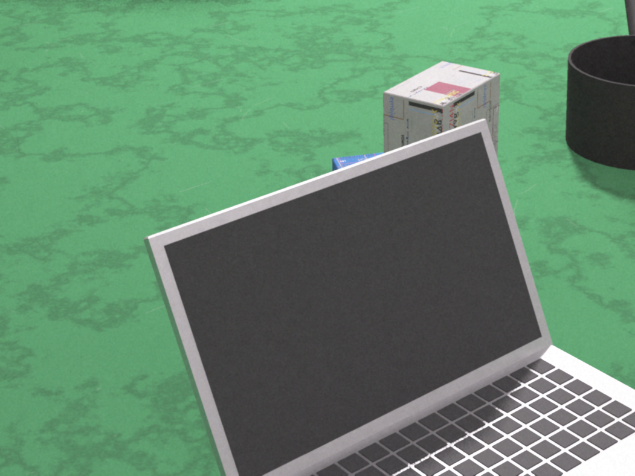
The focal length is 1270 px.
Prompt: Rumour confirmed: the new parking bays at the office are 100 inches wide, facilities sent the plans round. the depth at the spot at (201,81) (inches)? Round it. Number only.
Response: 64

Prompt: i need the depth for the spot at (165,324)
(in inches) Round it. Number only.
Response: 43

